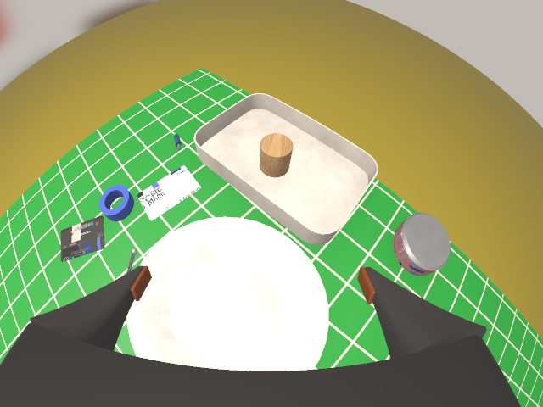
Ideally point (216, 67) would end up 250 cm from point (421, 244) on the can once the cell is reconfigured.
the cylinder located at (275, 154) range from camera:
32 cm
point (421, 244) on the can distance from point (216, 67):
194 cm
